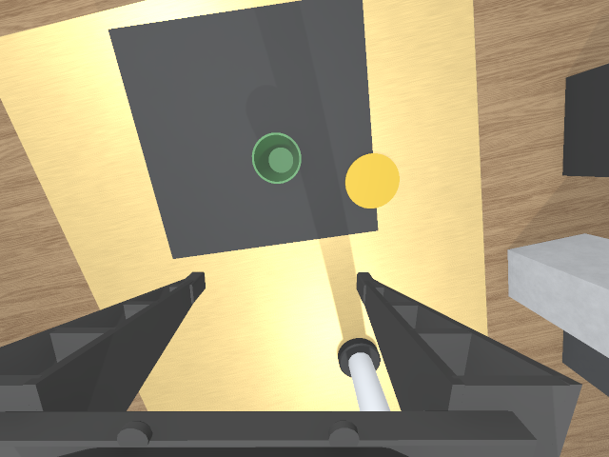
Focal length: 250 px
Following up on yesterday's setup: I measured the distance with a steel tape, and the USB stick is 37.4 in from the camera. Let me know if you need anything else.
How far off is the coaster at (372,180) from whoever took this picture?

Maybe 18 in.

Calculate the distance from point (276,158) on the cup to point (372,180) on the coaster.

They're about 7 in apart.

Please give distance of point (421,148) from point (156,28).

Looks like 18.9 in.

